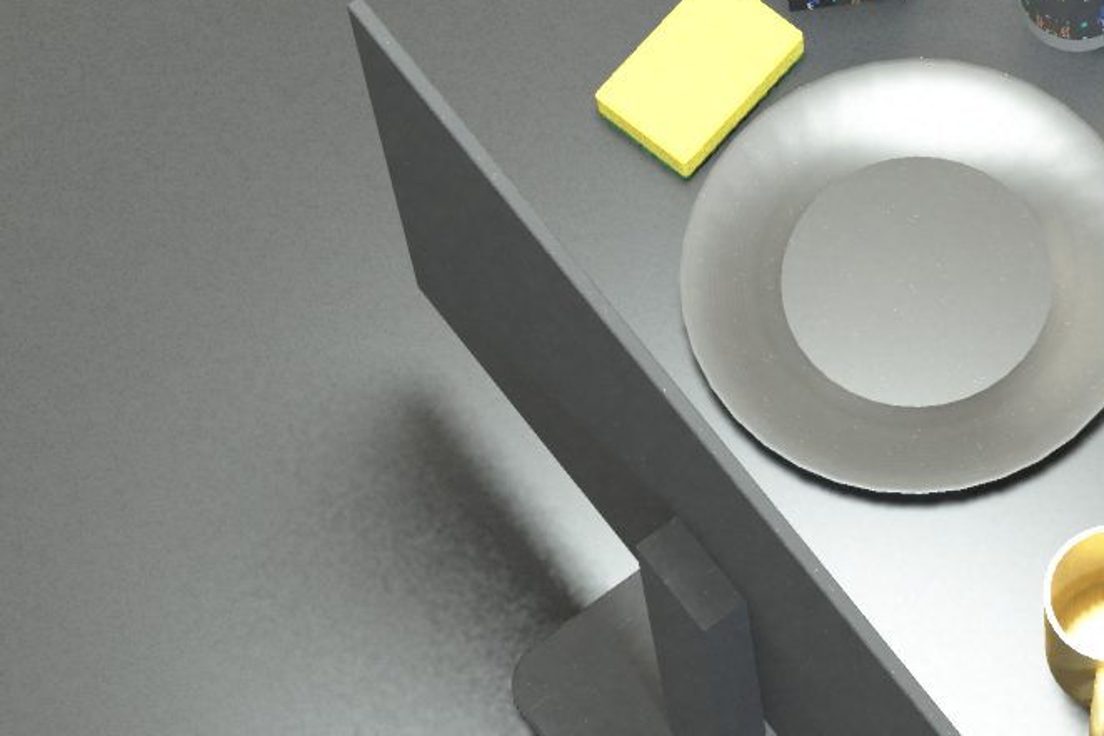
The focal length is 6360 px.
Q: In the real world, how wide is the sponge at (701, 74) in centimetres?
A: roughly 7 centimeters
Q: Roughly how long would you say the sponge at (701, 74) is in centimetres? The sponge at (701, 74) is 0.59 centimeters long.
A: 0.59 centimeters can't be right. It looks like about 10 centimeters.
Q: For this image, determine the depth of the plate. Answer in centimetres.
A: Depth: 338 centimeters.
